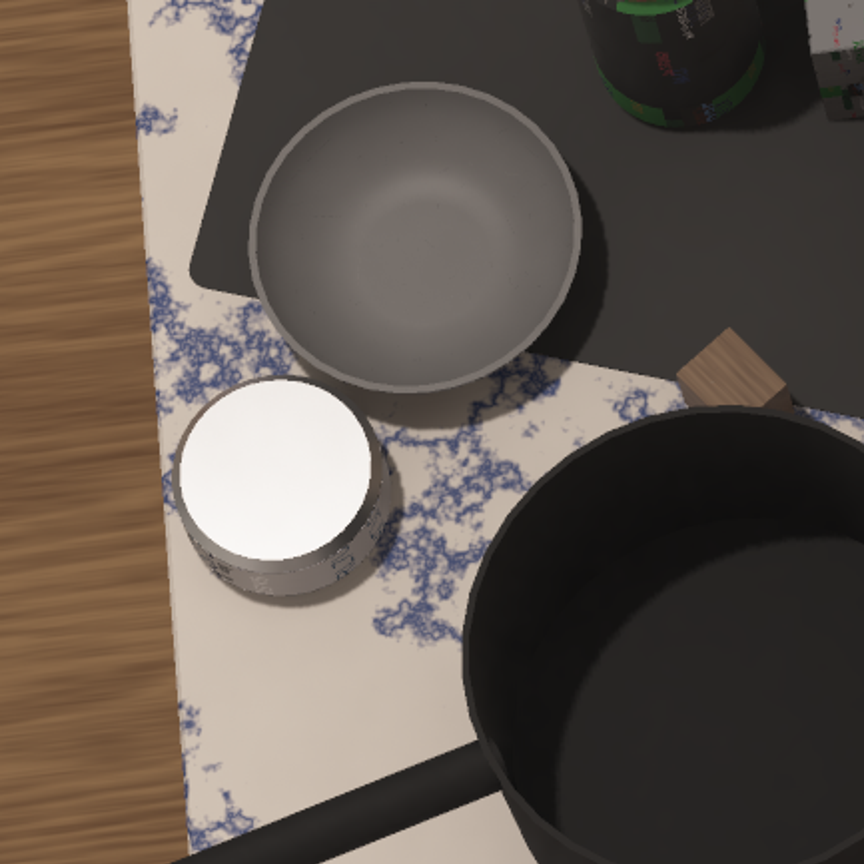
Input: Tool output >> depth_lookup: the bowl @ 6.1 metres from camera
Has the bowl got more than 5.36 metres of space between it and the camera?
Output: Yes
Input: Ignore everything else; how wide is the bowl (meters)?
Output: 0.18 metres
